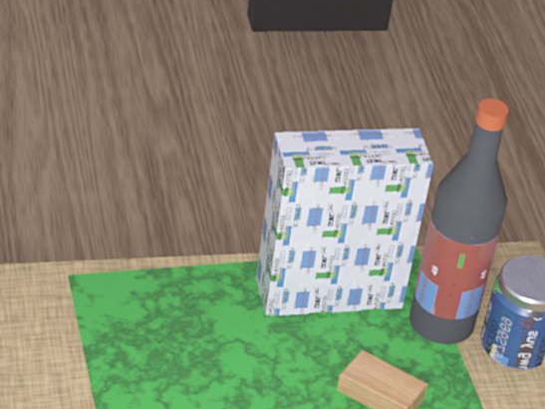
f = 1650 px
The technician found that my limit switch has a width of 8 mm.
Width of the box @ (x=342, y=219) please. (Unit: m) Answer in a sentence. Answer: It measures about 0.17 m.
